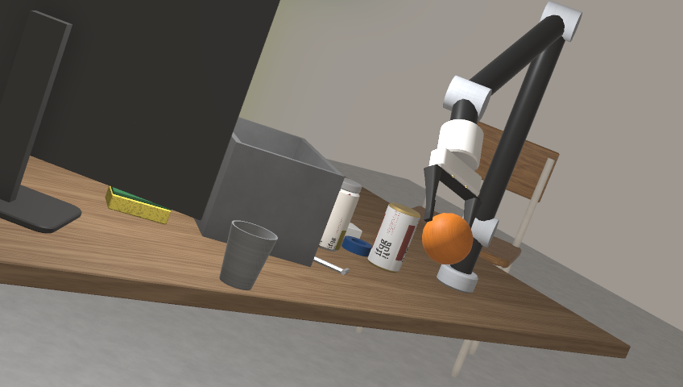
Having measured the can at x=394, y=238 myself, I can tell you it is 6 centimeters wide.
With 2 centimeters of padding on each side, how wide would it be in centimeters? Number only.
10
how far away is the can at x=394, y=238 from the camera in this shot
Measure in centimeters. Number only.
187
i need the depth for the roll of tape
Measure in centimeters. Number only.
193
